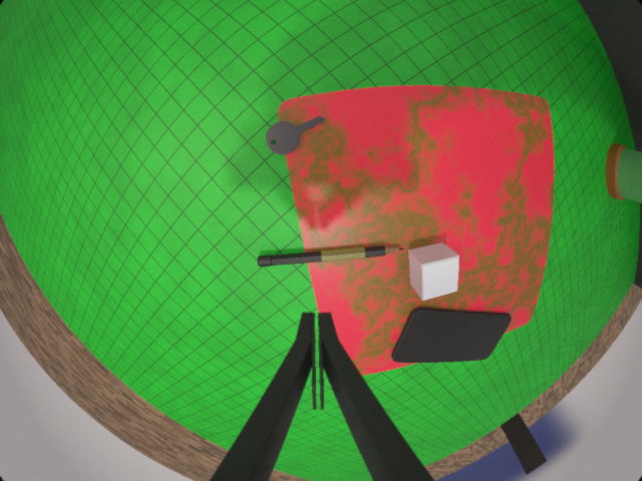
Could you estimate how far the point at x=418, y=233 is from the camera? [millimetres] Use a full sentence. The point at x=418, y=233 has a depth from the camera of 206 mm.
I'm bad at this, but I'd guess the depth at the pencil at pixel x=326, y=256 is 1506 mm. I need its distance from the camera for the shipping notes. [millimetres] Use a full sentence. The camera sees the pencil at pixel x=326, y=256 at a depth of 201 mm.
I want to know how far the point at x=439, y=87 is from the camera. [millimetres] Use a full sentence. The camera depth at the point at x=439, y=87 is 164 mm.
